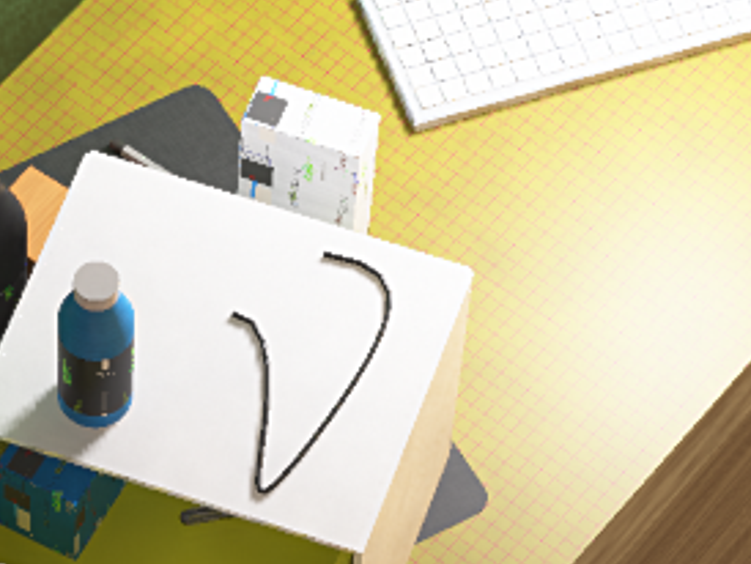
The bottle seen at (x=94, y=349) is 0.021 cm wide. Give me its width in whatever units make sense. About 5 cm, going by the photo. Is 0.021 cm a typo?
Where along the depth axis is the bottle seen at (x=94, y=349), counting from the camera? about 327 cm
